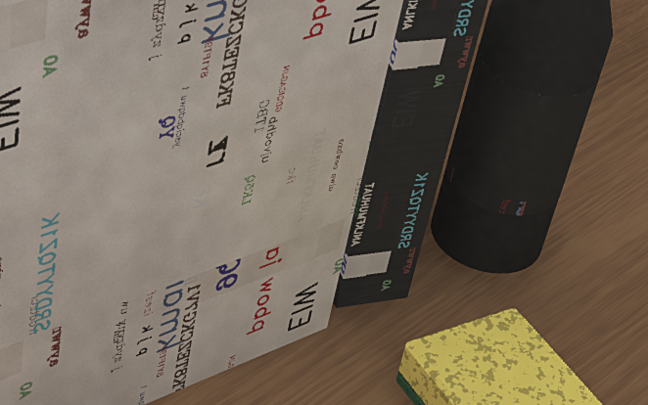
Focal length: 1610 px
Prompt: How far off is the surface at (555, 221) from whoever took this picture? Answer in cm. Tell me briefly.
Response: The camera sees the surface at (555, 221) at a depth of 88 centimetres.

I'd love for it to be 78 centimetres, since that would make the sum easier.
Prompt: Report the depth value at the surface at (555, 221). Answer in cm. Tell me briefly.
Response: The depth of the surface at (555, 221) is 88 centimetres.

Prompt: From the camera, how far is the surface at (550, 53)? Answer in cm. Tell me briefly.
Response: The distance from the camera to the surface at (550, 53) is 75 centimetres.

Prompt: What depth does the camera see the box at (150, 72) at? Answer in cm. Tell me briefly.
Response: Seen from the camera, the box at (150, 72) lies at a depth of 60 centimetres.

